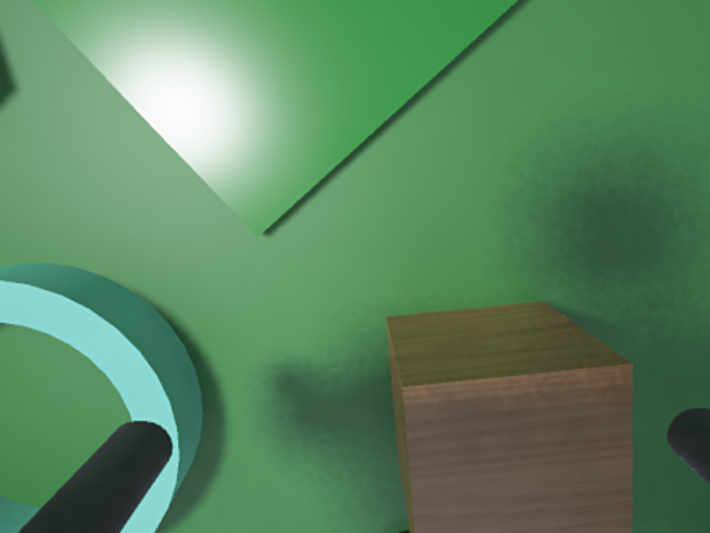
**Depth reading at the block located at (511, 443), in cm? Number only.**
11.8

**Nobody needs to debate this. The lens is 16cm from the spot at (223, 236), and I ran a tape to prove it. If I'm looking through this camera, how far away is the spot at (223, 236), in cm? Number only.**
16

